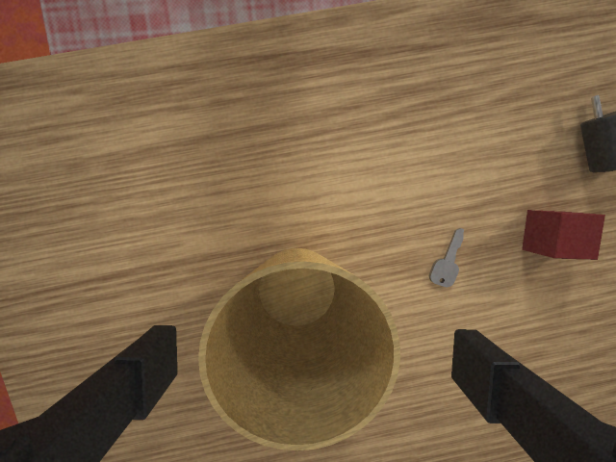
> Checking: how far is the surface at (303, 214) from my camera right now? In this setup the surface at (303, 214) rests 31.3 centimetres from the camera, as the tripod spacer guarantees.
31.3 centimetres
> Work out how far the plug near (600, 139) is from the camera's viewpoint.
roughly 29.5 centimetres
